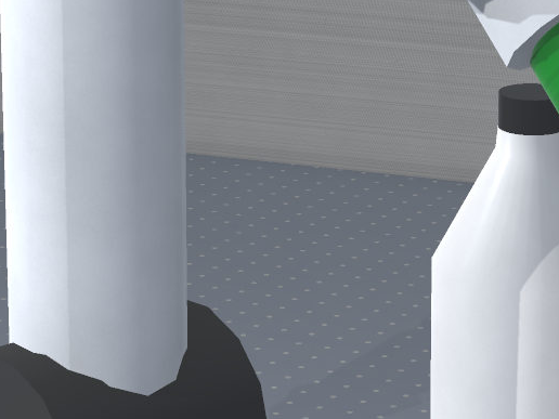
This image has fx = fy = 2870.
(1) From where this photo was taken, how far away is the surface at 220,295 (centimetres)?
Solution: 413 cm.
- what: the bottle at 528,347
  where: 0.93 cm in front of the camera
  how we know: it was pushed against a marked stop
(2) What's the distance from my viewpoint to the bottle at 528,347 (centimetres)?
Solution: Roughly 125 cm. The 0.93 cm figure must have the wrong number or unit.
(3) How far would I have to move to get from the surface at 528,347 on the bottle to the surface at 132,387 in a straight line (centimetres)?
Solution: 19 cm.
